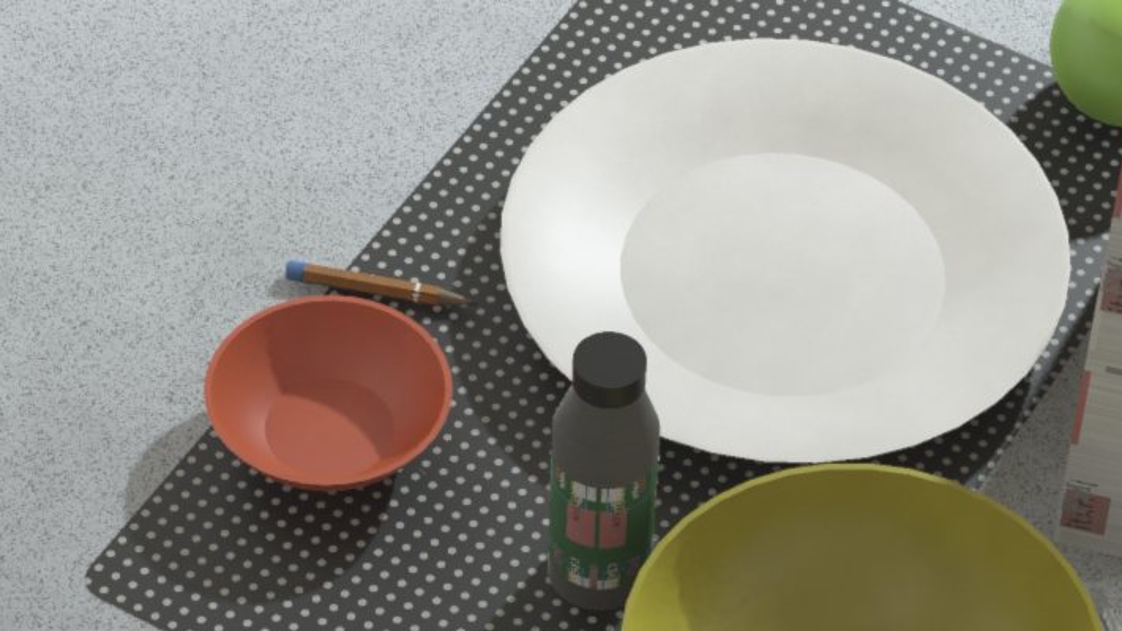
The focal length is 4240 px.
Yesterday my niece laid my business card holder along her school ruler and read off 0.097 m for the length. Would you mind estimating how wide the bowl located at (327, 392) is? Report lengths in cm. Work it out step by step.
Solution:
Distance from the camera ≈ 182.3 cm
Edges: (204, 392), (452, 392)
Size in the image = 452 − 204 = 248 px
True size = distance from the camera × size in the image ÷ focal length = 182.3 × 248 ÷ 4240 = 10.7 cm
